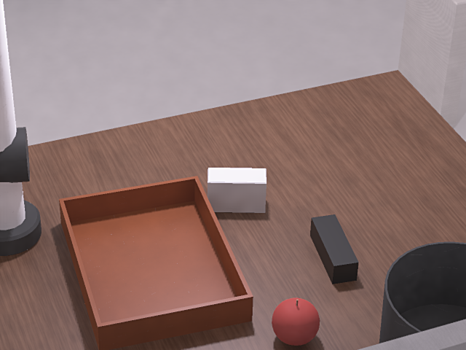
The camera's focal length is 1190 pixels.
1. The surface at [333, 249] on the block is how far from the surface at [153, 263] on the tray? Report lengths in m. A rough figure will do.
0.3
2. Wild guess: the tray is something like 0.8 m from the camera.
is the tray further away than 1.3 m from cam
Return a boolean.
true
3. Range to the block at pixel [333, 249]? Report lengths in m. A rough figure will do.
1.7
